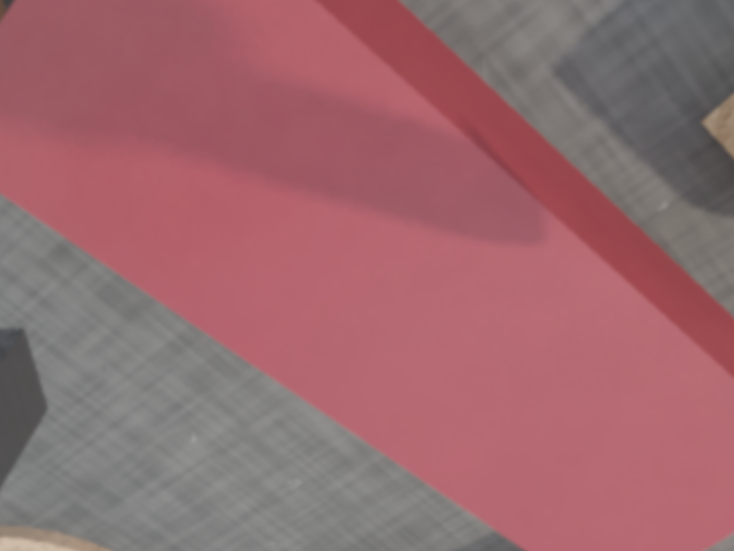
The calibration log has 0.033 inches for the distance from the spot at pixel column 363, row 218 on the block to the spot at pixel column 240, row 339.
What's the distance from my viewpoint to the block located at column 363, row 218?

about 4.5 inches

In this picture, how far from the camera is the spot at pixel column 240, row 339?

about 5.1 inches

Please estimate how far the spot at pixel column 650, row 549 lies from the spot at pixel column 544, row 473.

about 1.2 inches

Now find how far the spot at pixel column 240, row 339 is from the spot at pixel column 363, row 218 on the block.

Roughly 1.3 inches. The 0.033 inches figure must have the wrong number or unit.

